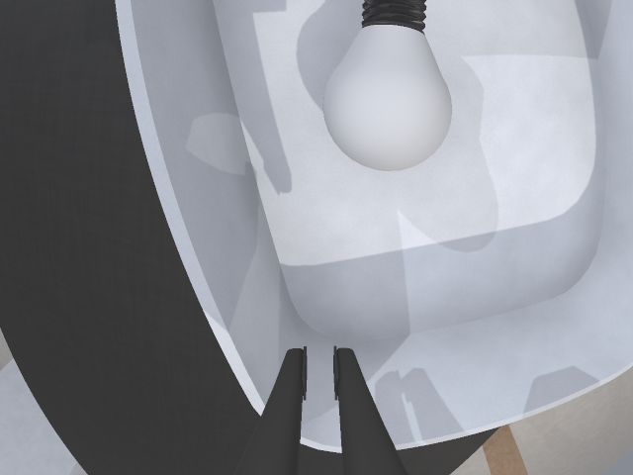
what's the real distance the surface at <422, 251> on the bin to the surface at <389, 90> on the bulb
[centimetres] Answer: 9.8 centimetres
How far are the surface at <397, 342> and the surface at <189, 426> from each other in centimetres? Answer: 22.8 centimetres
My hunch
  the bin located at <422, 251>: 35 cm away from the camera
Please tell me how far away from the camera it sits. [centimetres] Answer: 16.2 centimetres
